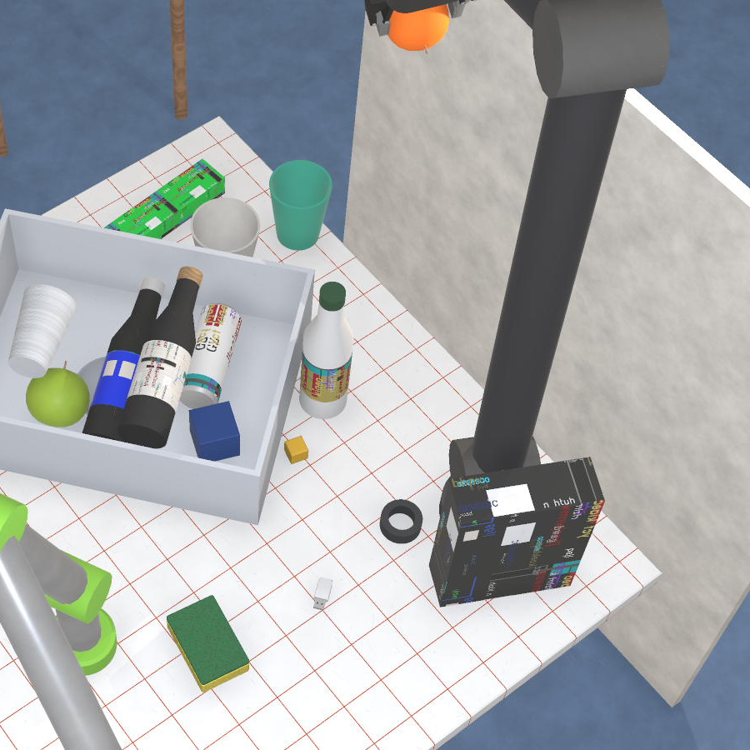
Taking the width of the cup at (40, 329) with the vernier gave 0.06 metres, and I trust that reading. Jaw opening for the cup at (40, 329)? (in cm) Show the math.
Real span = 6.0 cm (as stated)
Answer: 6.0 cm
